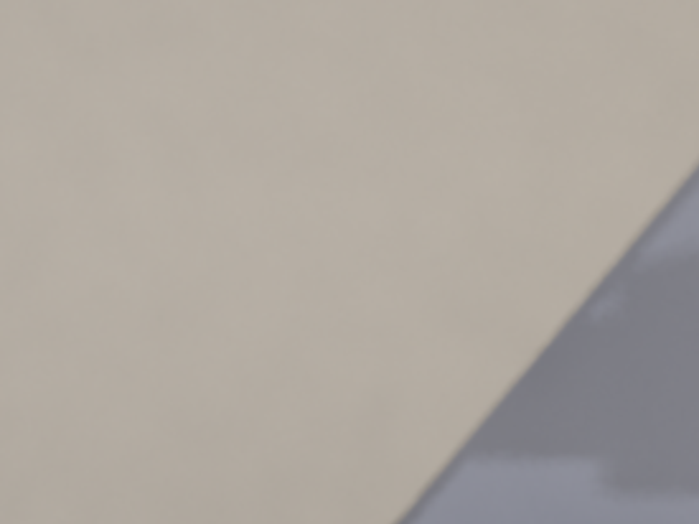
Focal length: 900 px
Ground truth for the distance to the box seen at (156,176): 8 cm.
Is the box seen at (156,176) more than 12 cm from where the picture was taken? No.
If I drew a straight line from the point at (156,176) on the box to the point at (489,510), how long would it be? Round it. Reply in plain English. It comes to 10 cm.
